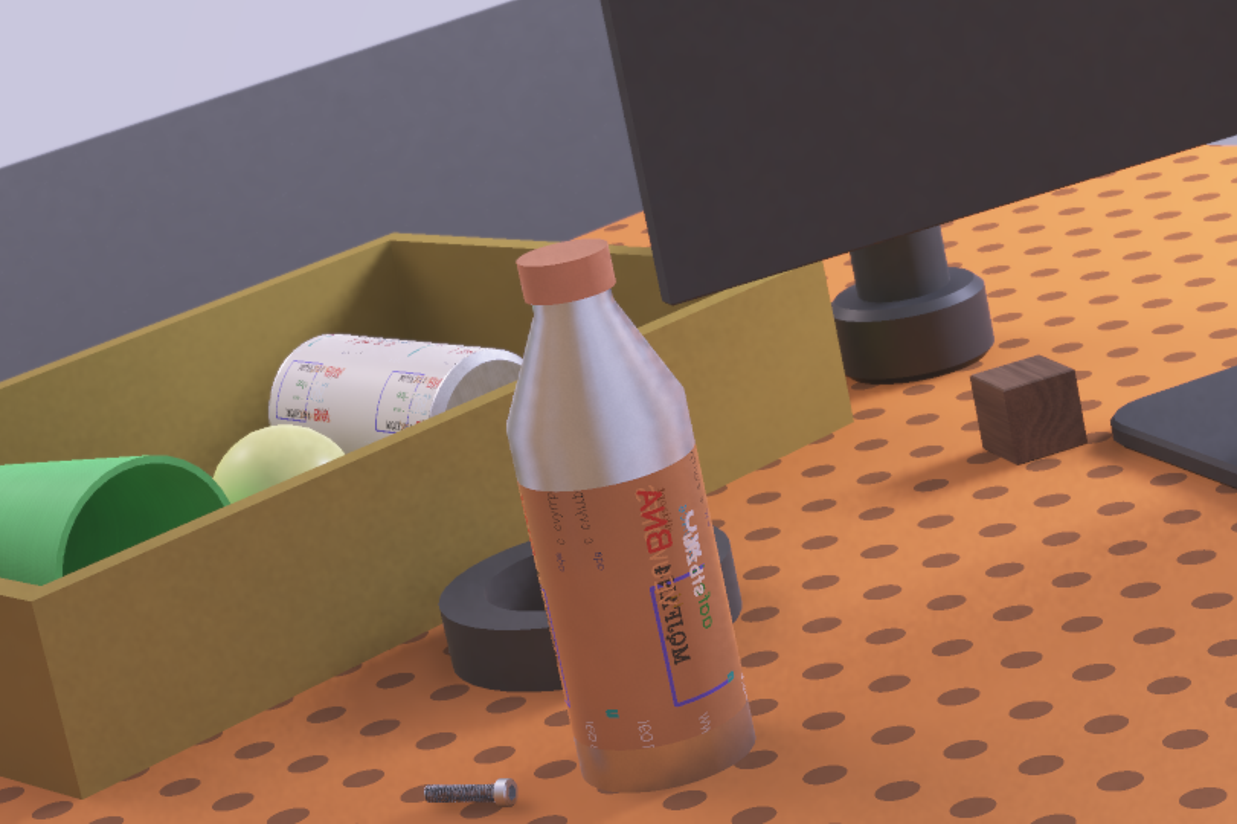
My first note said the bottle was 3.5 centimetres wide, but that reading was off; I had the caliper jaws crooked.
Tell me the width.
~5.8 centimetres
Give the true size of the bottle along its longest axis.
~18 centimetres
